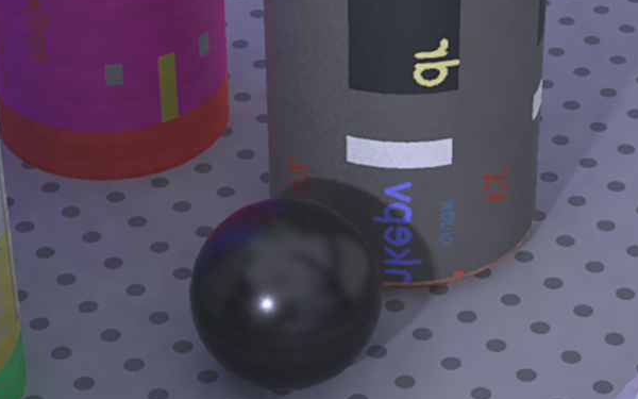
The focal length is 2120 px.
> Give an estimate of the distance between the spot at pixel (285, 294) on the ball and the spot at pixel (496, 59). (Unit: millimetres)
73 mm
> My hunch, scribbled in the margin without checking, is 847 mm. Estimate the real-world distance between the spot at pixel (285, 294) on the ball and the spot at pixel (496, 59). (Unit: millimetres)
73 mm
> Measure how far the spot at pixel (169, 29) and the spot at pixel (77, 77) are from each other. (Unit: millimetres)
26 mm
